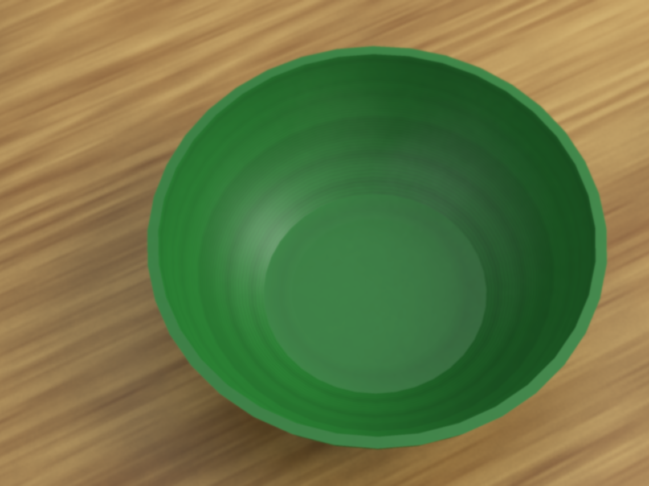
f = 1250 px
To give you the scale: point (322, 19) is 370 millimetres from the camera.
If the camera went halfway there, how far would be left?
185 millimetres.
